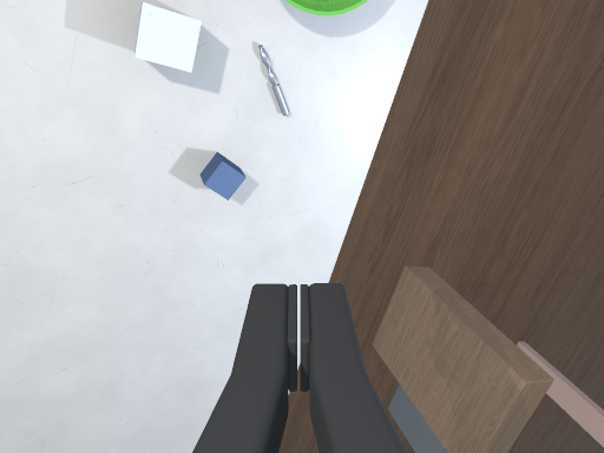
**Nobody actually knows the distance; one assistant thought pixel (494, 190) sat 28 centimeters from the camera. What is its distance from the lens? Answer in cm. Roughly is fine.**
It's 177 centimeters away.

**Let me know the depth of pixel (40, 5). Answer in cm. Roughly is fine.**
Estimated at 31 centimeters.

